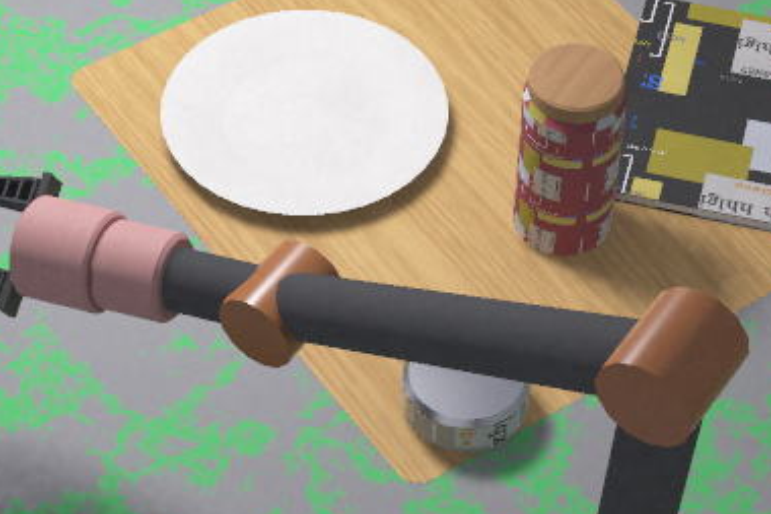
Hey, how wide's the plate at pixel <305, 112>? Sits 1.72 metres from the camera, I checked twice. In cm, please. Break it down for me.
Depth ~ 172.0 cm (your figure)
Opposite edges: (161, 112), (447, 112)
Size in pixels = 447 - 161 = 286 px
Focal length ~ 2340 px
Actual size = depth * size in pixels / focal length = 172.0 * 286 / 2340 = 21.0 cm
